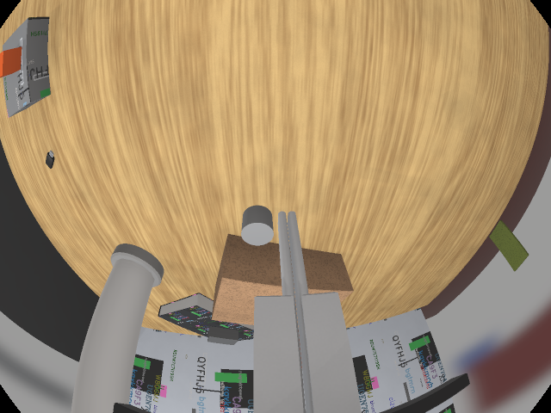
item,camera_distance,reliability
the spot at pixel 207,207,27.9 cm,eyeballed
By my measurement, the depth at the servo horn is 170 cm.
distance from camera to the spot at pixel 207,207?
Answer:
20.9 cm
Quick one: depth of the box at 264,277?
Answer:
20.1 cm
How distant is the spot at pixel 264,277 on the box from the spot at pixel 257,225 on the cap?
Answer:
5.6 cm
